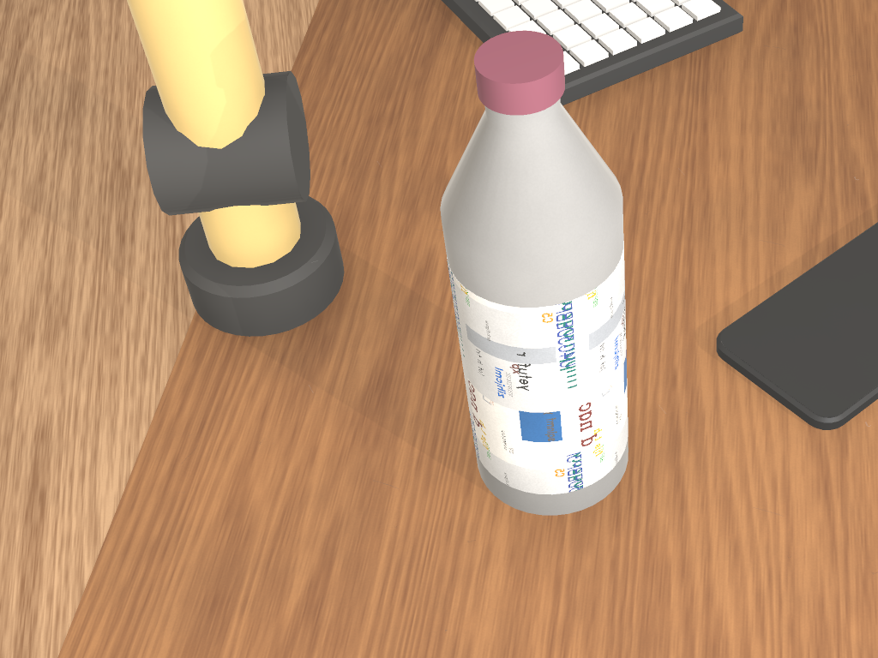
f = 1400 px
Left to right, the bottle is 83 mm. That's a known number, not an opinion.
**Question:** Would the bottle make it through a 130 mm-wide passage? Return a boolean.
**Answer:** True

